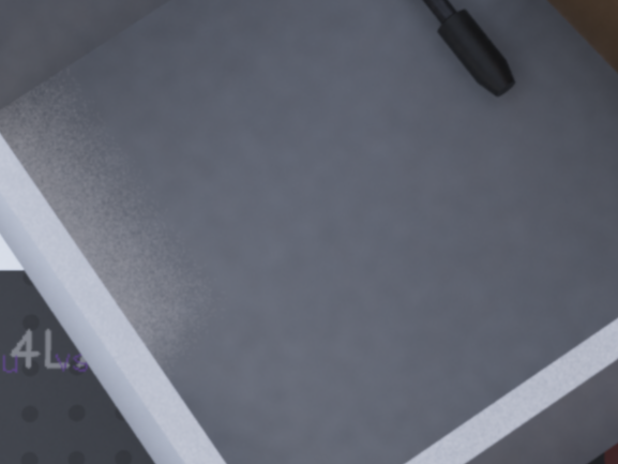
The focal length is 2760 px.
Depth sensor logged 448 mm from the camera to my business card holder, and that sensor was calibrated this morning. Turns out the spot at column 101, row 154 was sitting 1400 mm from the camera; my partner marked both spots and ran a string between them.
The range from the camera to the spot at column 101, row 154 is 1400 mm.
